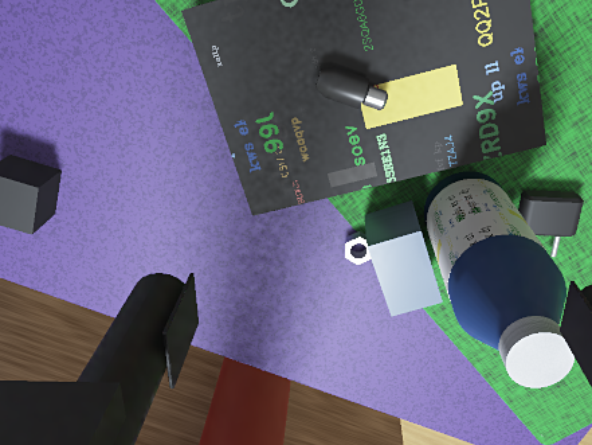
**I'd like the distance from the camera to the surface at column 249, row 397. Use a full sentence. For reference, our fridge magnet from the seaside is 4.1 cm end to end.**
Measured from the camera, the surface at column 249, row 397 is 64.7 cm away.

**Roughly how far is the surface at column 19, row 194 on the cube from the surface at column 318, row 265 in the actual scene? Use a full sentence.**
The 3D distance between the surface at column 19, row 194 on the cube and the surface at column 318, row 265 comes to 20.5 cm.

